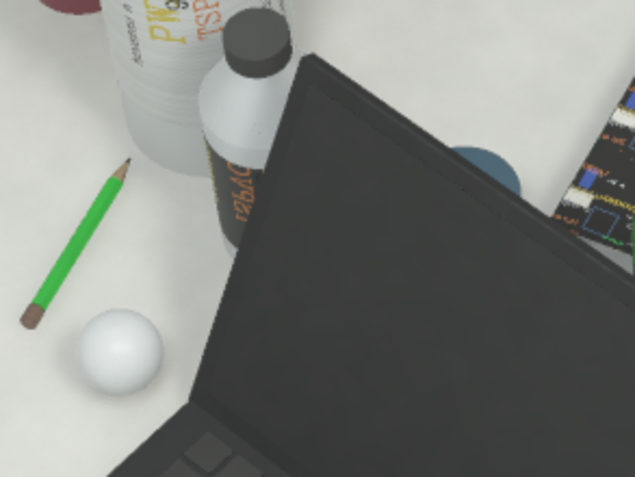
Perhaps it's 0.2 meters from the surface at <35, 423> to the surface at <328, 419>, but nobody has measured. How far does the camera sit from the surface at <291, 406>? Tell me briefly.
Looks like 1.53 meters.
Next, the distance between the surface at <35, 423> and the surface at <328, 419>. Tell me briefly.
Approximately 0.15 meters.
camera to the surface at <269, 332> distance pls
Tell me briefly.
Roughly 1.52 meters from the viewpoint.
